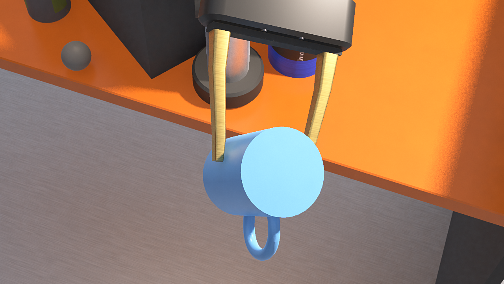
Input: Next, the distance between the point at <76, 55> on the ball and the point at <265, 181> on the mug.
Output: 585 millimetres
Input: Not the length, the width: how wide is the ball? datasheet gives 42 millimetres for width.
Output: 42 millimetres
